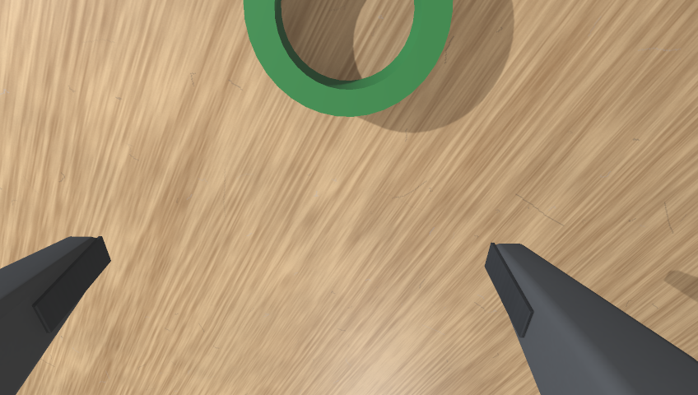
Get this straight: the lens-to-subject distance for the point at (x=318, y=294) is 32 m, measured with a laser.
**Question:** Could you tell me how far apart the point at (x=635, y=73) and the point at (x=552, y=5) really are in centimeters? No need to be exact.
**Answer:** 7 cm

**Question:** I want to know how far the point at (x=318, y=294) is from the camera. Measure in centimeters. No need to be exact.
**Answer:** About 32 cm, going by the photo. Is 32 m a typo?

